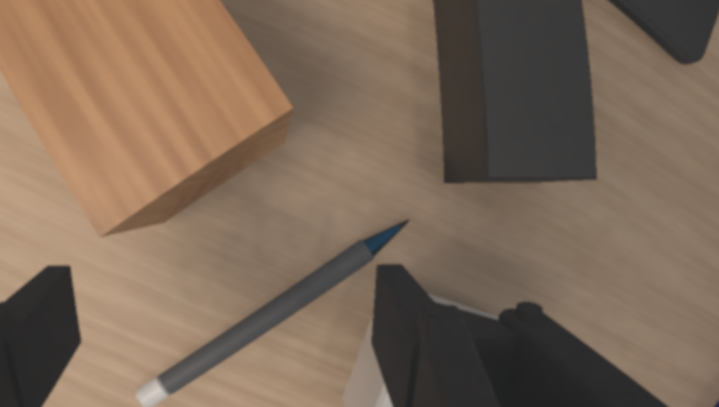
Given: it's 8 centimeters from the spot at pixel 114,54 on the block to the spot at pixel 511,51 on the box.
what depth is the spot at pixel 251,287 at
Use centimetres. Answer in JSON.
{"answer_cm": 14}
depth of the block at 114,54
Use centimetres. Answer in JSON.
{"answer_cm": 8.3}
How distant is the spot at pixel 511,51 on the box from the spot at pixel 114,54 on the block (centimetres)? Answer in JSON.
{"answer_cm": 8}
